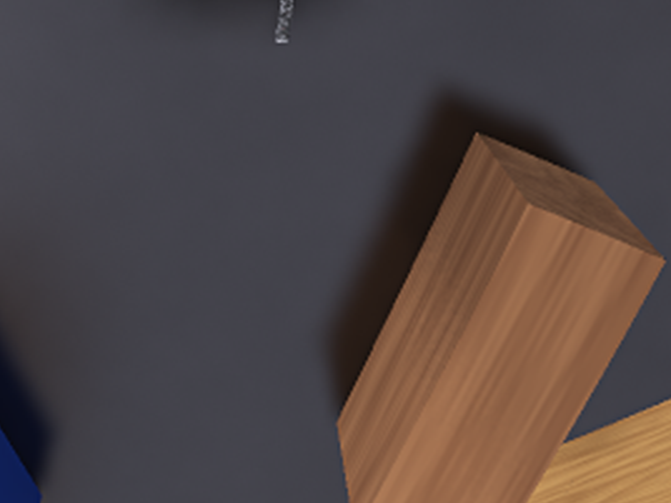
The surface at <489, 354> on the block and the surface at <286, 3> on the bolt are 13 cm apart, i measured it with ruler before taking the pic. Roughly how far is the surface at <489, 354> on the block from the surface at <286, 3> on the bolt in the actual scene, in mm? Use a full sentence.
The distance from the surface at <489, 354> on the block to the surface at <286, 3> on the bolt is 130 mm.
